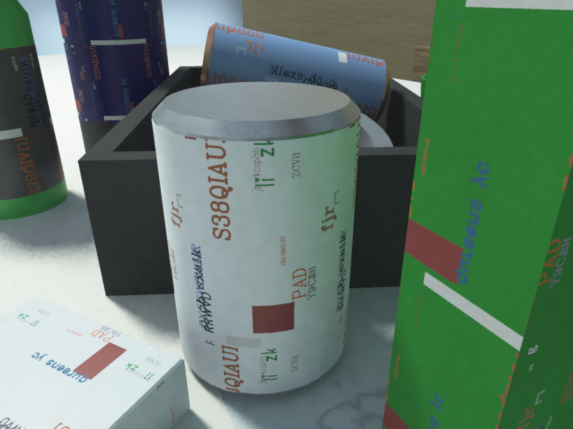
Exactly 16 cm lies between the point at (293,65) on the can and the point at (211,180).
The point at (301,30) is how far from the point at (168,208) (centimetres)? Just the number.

395.5

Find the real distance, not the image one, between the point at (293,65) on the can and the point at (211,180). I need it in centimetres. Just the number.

16

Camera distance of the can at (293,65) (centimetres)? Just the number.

25.2

